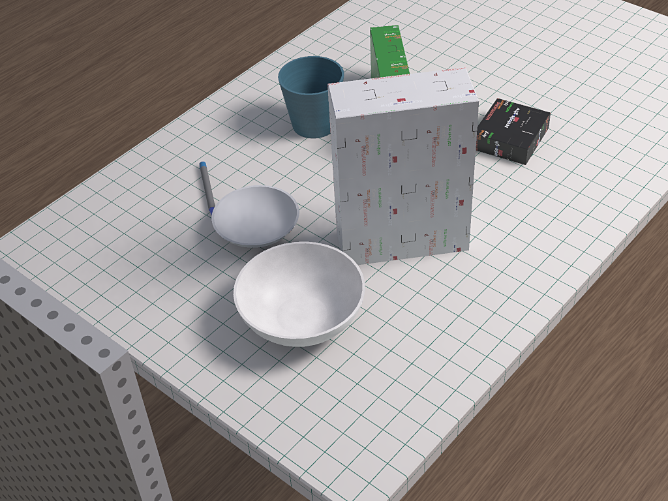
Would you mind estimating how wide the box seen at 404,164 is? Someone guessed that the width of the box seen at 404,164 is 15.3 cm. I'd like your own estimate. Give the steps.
Distance from the camera ≈ 113.2 cm
Opposite edges: (332, 171), (474, 162)
Span in pixels = √((474 - 332)² + (171 - 162)²) = 142 px
Focal length ≈ 1030 px
True span = distance from the camera × span in pixels / focal length = 113.2 × 142 / 1030 = 15.6 cm
